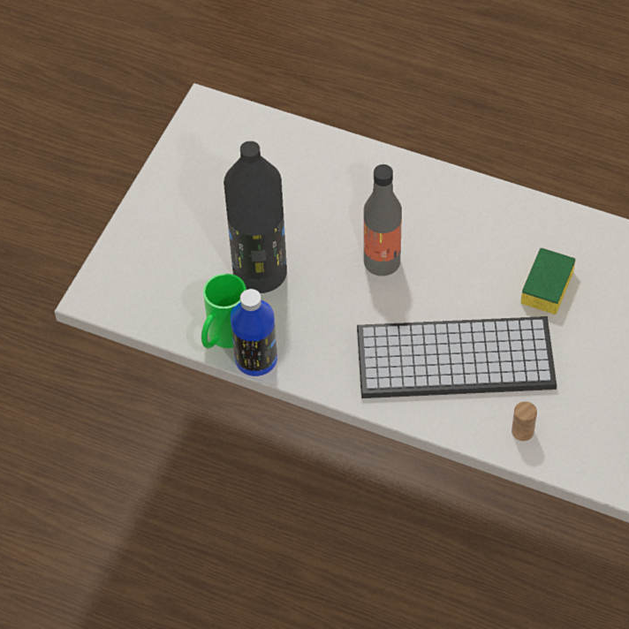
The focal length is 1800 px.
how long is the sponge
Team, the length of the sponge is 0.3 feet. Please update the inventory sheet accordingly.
0.3 feet
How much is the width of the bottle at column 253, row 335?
0.2 feet
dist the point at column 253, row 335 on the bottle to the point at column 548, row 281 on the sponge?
1.5 feet
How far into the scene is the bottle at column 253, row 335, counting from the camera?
8.1 feet
